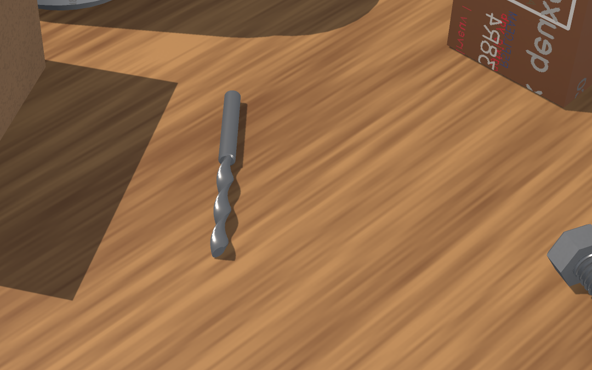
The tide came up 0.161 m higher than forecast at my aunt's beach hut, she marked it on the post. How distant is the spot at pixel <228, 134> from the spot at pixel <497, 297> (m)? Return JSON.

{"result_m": 0.082}

